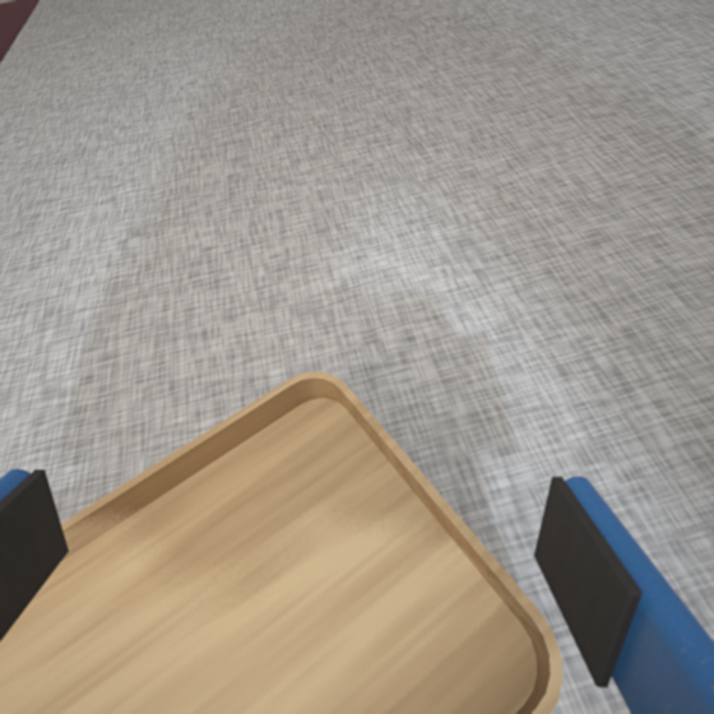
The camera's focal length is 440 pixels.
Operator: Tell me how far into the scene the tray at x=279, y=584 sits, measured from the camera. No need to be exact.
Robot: About 14 cm.
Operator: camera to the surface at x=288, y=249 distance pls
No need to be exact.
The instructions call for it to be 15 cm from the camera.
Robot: About 23 cm.
